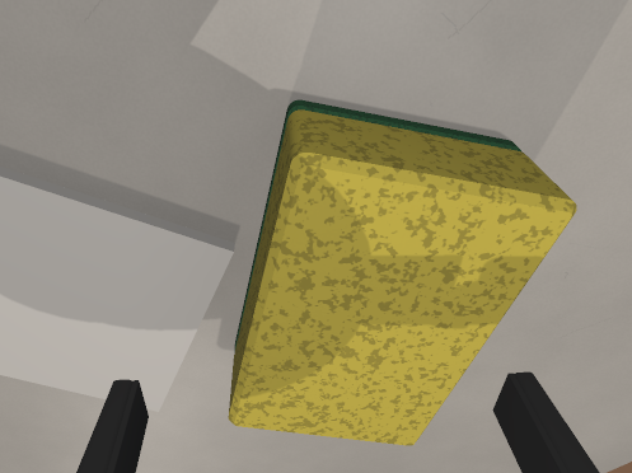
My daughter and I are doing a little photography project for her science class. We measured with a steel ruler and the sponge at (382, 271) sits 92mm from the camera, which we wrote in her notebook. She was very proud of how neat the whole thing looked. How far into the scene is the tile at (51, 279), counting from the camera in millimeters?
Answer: 118
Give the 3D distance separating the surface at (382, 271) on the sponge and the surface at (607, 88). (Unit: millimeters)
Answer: 64
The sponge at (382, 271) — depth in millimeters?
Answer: 92
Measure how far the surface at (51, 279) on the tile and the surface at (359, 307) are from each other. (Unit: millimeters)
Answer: 84
